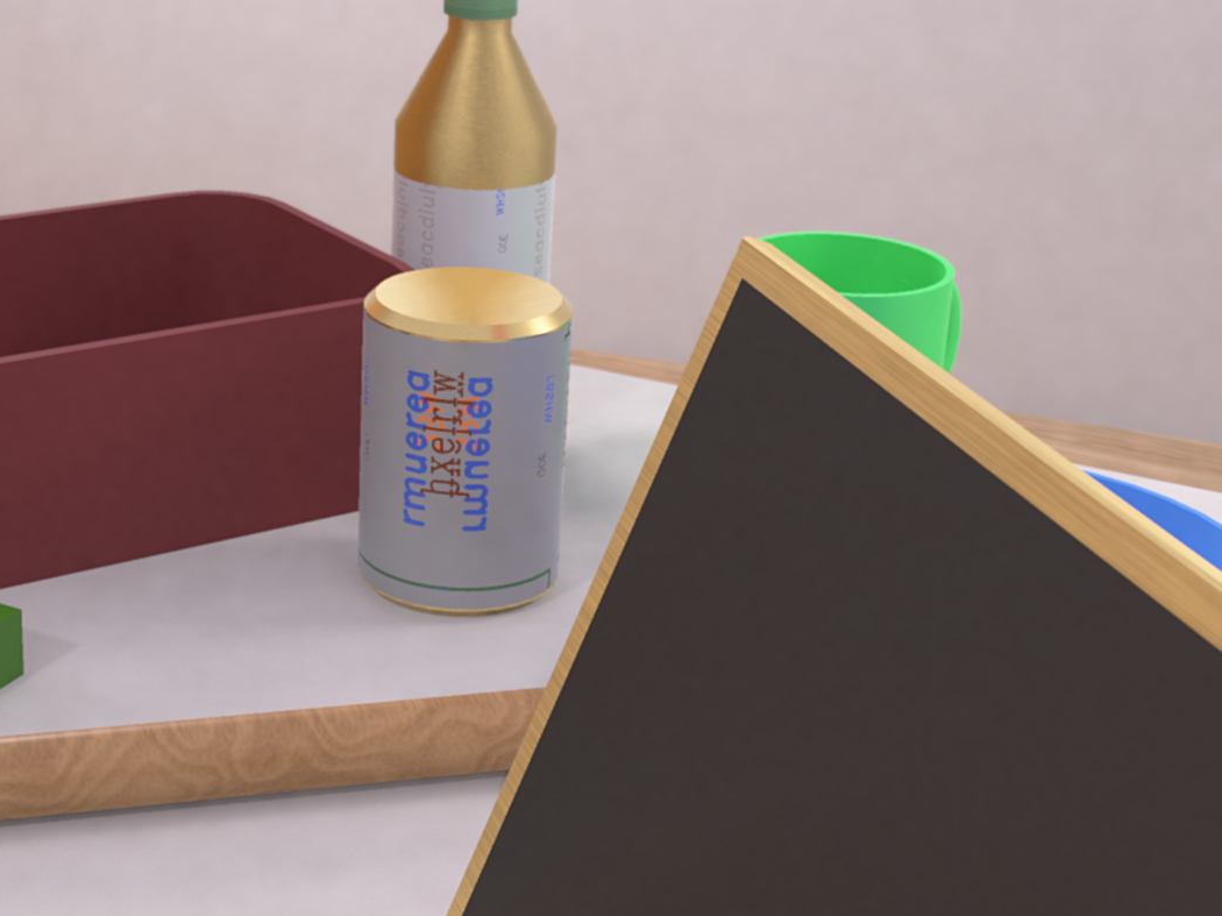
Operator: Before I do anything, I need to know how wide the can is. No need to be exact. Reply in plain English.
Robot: 0.07 metres or so.
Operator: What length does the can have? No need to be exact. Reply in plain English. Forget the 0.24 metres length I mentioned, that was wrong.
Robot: Roughly 0.13 metres.
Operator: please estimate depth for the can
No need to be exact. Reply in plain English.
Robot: Roughly 0.82 metres.
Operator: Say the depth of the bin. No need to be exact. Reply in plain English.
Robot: The camera is 0.86 metres from the bin.
